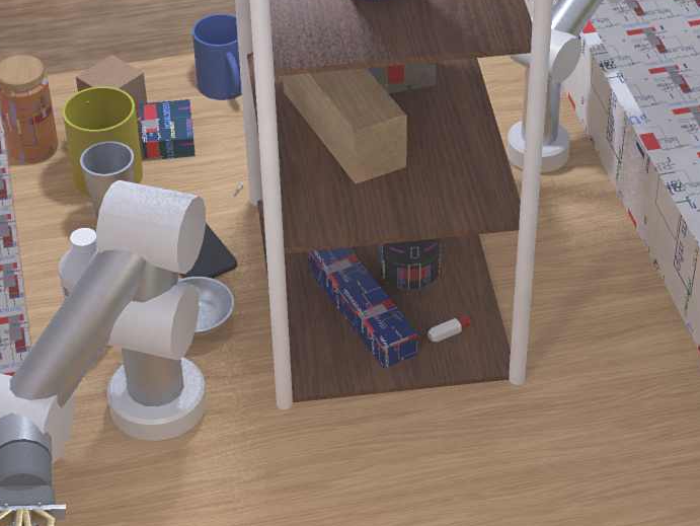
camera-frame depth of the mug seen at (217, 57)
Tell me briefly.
Estimated at 2.37 metres.
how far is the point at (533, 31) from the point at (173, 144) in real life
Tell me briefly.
Around 0.75 metres.
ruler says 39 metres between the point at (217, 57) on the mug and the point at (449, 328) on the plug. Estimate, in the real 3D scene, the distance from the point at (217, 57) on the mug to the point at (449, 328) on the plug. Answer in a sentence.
I think there's been a mix-up: it looks like 0.56 metres, not 39 metres.
